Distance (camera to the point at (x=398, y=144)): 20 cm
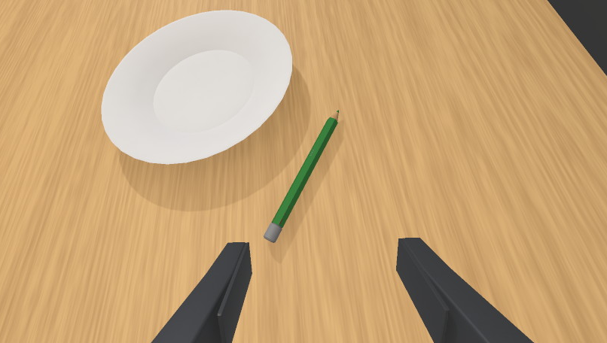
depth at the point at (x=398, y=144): 20 cm
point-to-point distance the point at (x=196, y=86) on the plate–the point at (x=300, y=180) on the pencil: 14.4 cm
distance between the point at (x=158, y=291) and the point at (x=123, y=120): 14.7 cm
